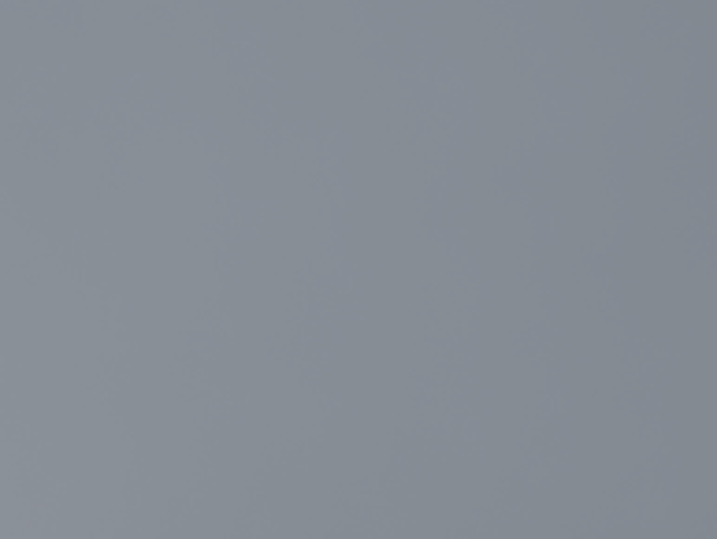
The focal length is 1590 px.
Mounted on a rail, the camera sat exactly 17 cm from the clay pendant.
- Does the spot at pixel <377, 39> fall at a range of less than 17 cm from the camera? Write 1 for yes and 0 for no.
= 0
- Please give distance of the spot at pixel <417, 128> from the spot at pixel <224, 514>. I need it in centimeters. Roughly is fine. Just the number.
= 7
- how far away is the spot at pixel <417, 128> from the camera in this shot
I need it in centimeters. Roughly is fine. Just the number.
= 26
